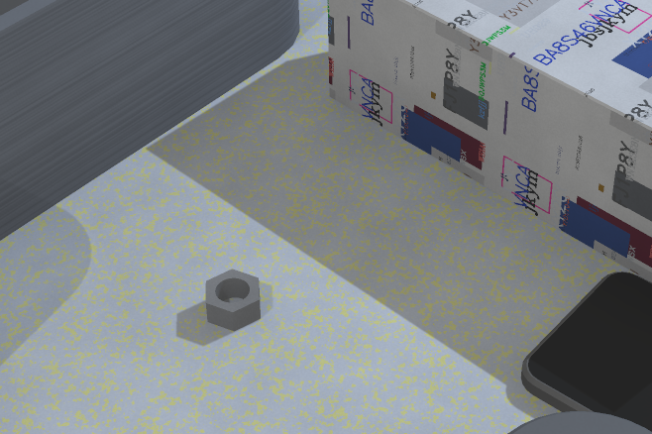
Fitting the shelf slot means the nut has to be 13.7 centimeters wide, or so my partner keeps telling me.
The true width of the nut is 1.9 centimeters.
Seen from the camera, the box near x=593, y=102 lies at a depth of 55 centimeters.
